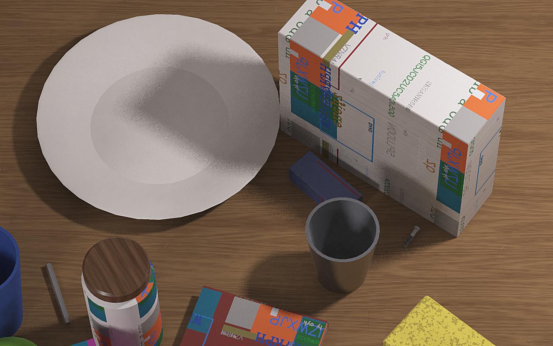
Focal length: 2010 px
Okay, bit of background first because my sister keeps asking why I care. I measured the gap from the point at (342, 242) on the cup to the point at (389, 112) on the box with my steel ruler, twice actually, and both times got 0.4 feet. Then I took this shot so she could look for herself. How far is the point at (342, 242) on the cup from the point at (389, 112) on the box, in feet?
0.4 feet.
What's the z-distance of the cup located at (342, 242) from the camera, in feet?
5.1 feet.
